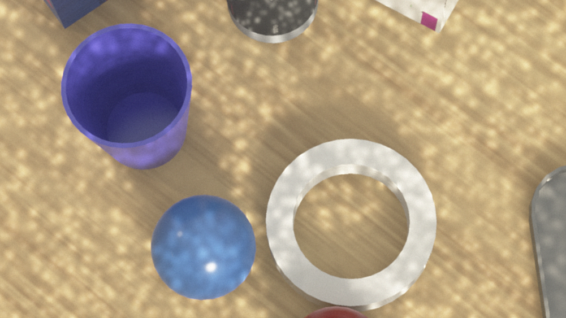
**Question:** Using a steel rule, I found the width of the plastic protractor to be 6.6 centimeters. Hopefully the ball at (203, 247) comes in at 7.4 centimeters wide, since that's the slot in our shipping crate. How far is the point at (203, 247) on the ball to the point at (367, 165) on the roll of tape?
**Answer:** 12.8 centimeters.

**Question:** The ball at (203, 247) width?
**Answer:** 6.5 centimeters.

